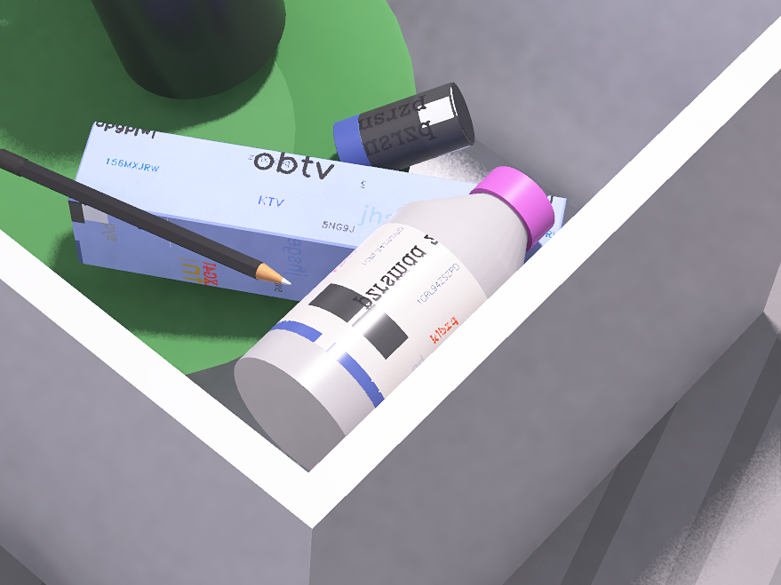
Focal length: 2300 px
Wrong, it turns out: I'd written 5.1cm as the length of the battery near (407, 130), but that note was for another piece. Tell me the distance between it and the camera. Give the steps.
True span ≈ 5.3 cm
Endpoints: (338, 155), (468, 111)
Span in the image = √((468 - 338)² + (155 - 111)²) = 137 px
Distance = focal length × true span / span in the image = 2300 × 5.3 / 137 = 89.0 cm
